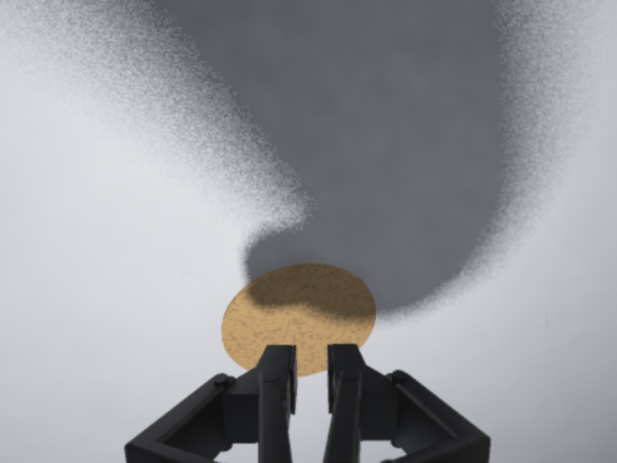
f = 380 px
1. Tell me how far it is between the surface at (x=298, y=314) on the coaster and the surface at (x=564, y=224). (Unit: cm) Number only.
18.1
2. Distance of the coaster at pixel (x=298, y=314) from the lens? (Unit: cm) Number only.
23.7
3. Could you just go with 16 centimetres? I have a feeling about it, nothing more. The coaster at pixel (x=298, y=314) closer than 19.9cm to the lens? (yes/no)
No.
